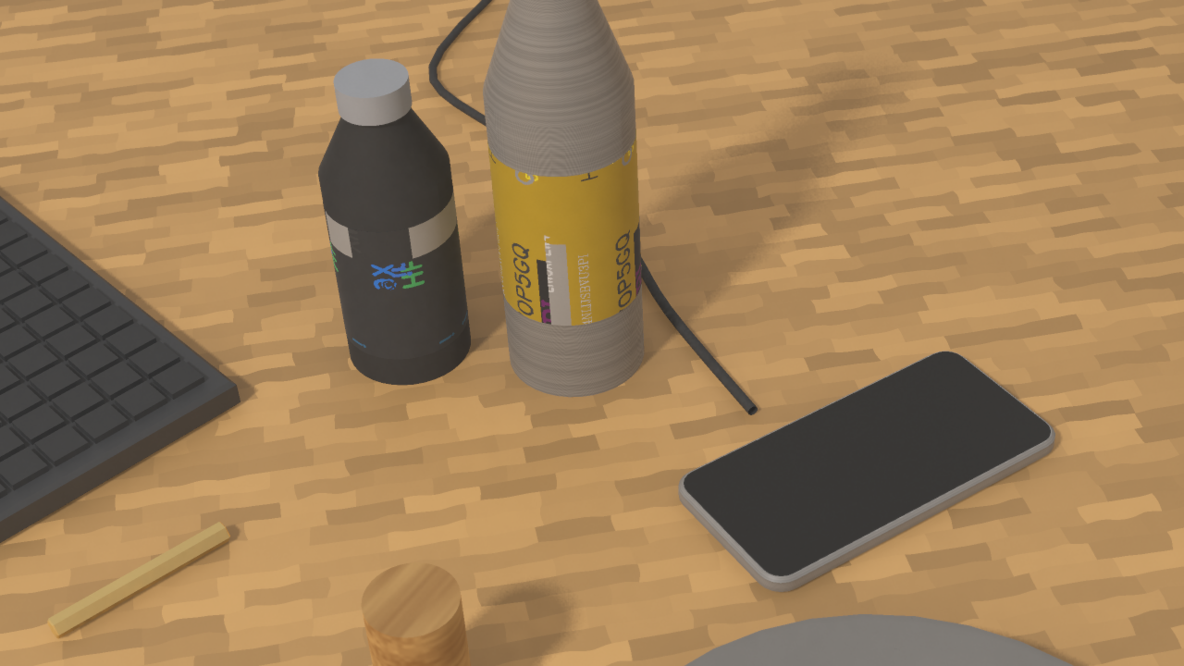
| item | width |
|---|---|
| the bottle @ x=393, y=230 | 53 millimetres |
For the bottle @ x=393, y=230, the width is 53 millimetres.
